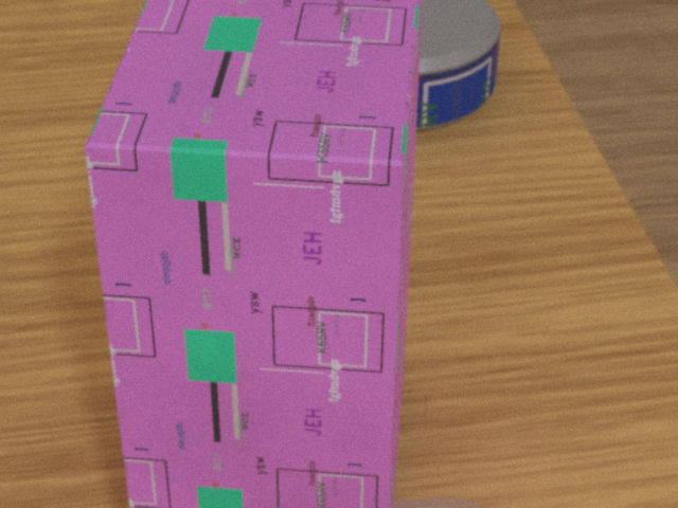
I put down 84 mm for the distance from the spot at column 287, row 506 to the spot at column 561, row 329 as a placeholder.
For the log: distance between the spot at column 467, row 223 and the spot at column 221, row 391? Roughly 222 mm
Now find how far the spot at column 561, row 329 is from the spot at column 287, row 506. Roughly 165 mm
